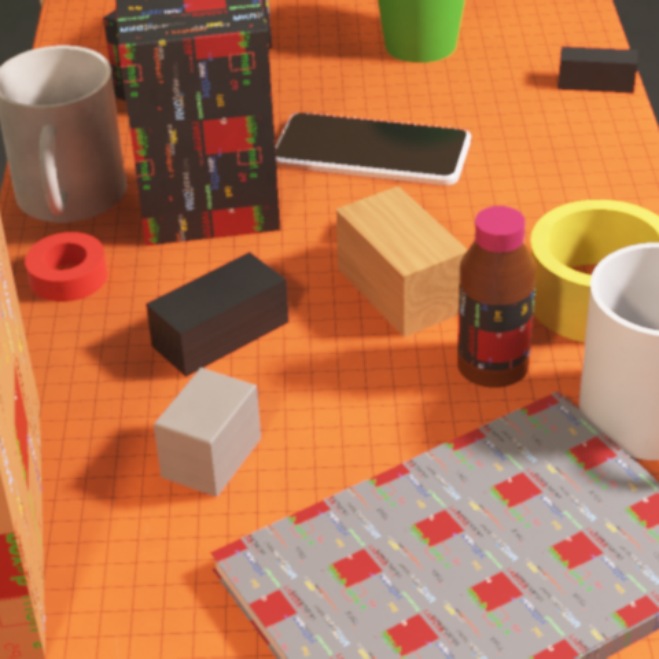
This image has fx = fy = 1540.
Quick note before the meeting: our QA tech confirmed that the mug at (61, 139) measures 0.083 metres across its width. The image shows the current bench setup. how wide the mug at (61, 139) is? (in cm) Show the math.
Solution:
True size = 8.3 cm (given)
No estimate is needed, so the answer is 8.3 cm.
